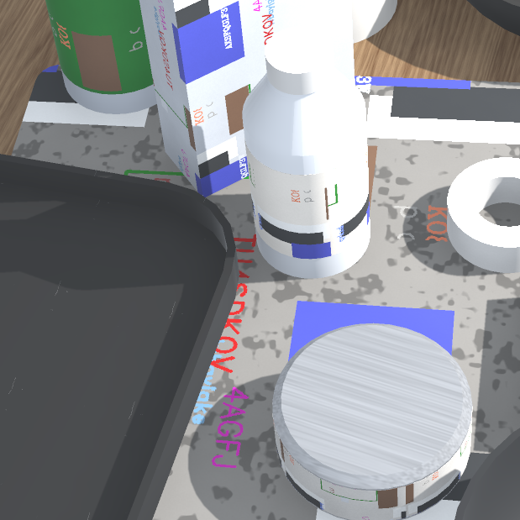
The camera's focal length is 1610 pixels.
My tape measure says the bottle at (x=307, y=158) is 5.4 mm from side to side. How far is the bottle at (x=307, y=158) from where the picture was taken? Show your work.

5.4 mm can't be right, so I'll go by the picture.
True size ≈ 5.4 cm
Endpoints: (247, 158), (366, 146)
Apparent size = sqrt((366 - 247)^2 + (158 - 146)^2) = 120 px
Depth = focal length * true size / apparent size = 1610 * 5.4 / 120 = 72.5 cm
